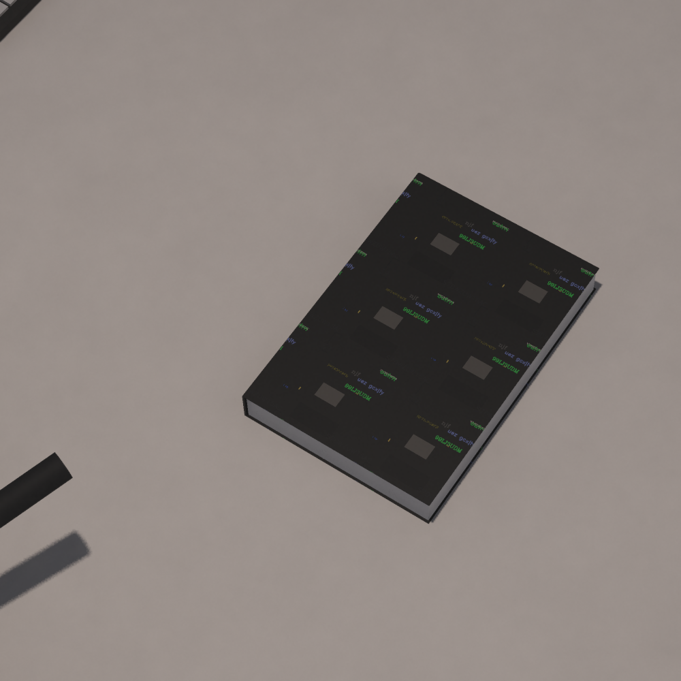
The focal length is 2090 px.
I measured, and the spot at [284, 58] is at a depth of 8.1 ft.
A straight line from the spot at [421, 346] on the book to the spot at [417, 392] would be 0.2 ft long.
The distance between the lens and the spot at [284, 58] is 8.1 ft.
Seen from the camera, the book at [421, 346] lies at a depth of 7.3 ft.
